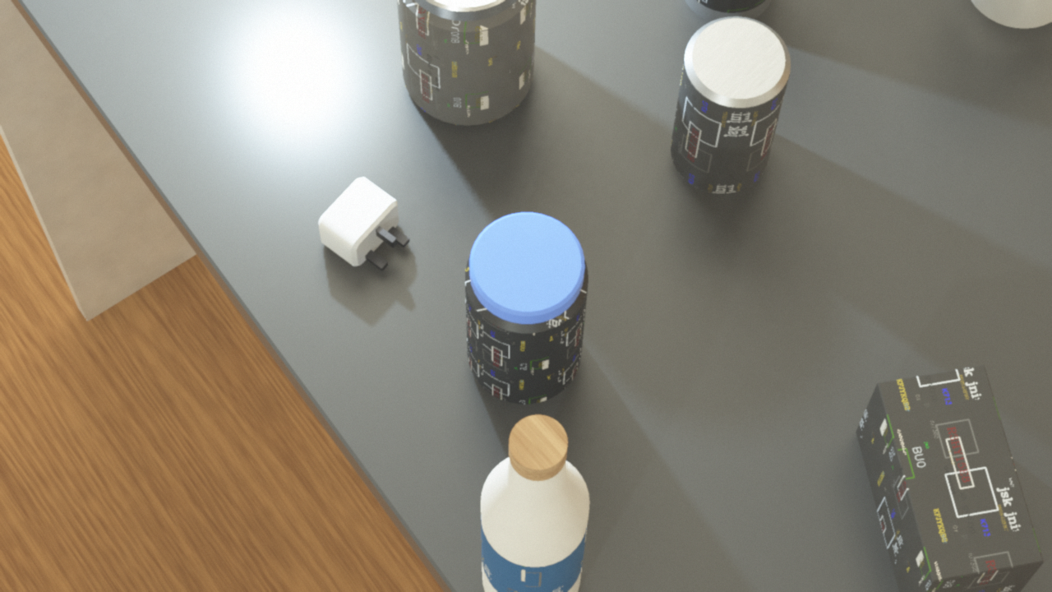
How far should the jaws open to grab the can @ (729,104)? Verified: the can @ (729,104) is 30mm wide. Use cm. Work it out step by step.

Physical span ≈ 3.0 cm (as stated)
Answer: 3.0 cm
